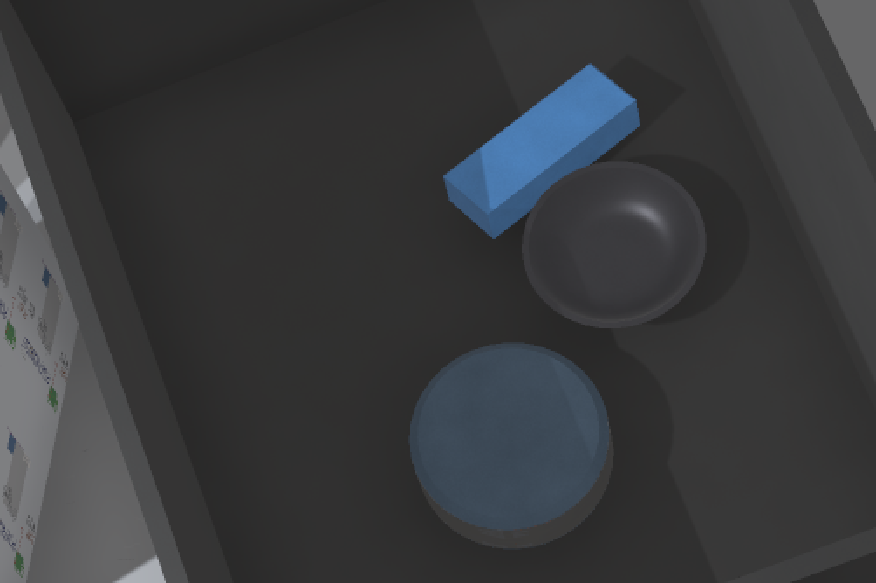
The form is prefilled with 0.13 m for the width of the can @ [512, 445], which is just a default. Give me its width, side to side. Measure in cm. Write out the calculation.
Distance ≈ 128.4 cm
Endpoints: (416, 473), (605, 419)
Apparent span = sqrt((605 - 416)^2 + (473 - 419)^2) = 197 px
Focal length ≈ 3020 px
True span = distance * apparent span / focal length = 128.4 * 197 / 3020 = 8.4 cm
